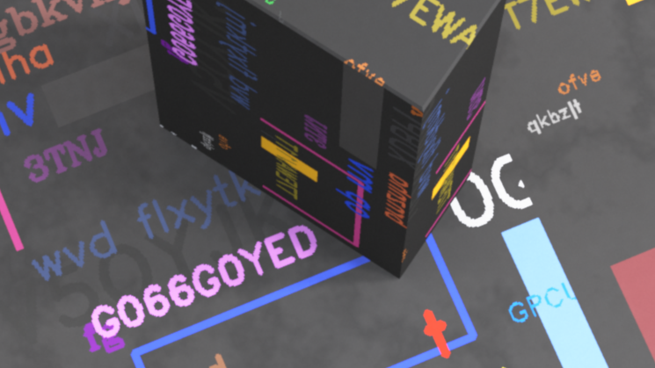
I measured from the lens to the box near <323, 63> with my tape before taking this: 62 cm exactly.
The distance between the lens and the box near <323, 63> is 62 cm.
